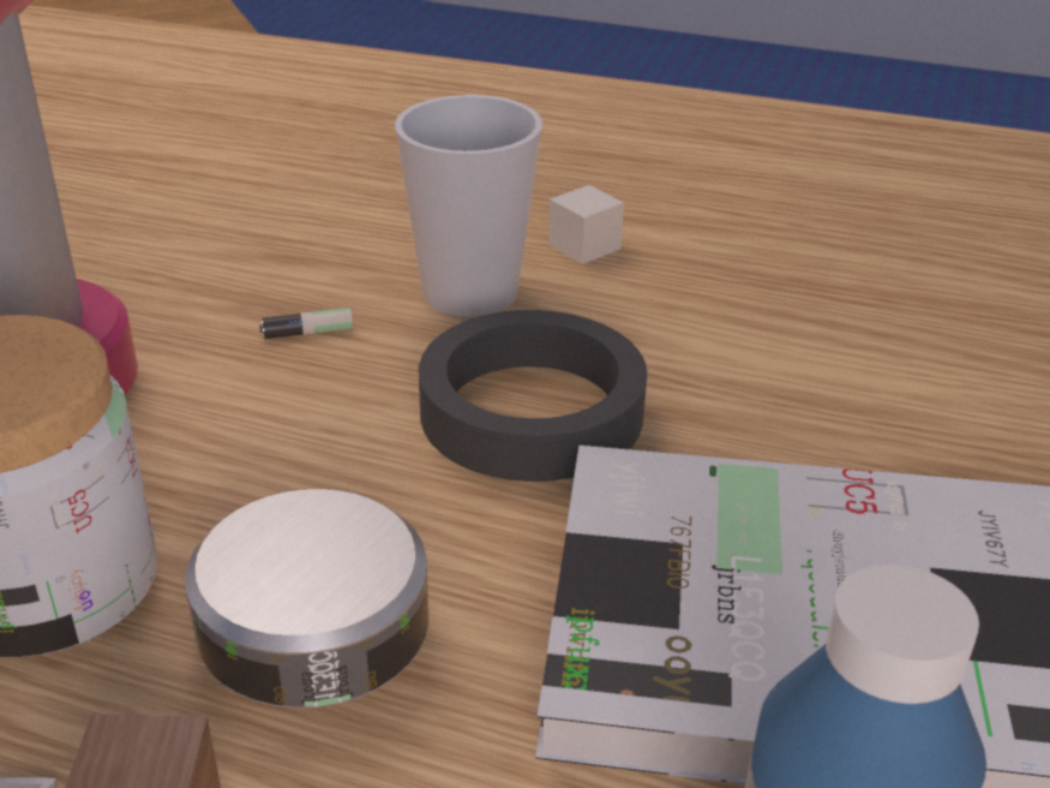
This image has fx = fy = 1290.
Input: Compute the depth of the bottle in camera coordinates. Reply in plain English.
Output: The camera is separated from the bottle by 286 millimetres.
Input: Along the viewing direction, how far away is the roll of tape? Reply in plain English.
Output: The camera depth at the roll of tape is 606 millimetres.
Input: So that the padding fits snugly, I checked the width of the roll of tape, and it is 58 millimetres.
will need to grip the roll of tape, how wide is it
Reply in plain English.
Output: For the roll of tape, the width is 58 millimetres.
